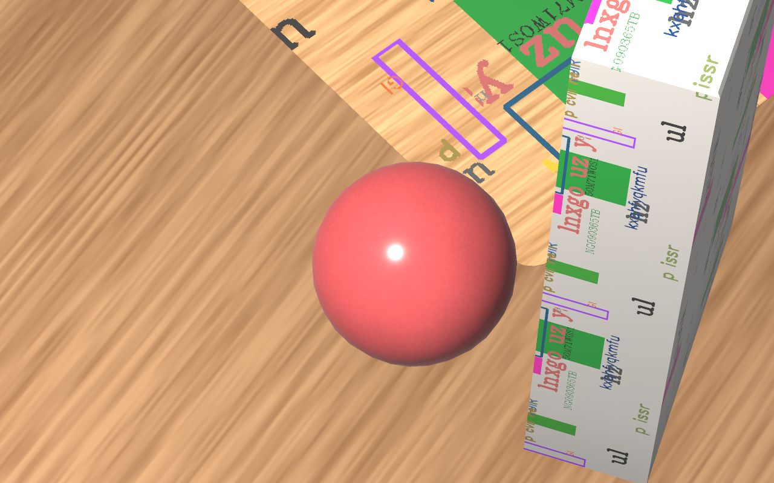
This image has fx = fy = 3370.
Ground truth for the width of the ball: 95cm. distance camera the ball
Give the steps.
95cm can't be right, so I'll go by the picture.
Real span ≈ 5.6 cm
Endpoints: (323, 218), (505, 309)
Apparent span = sqrt((505 - 323)^2 + (309 - 218)^2) = 203 px
Distance = focal length * real span / apparent span = 3370 * 5.6 / 203 = 93.0 cm
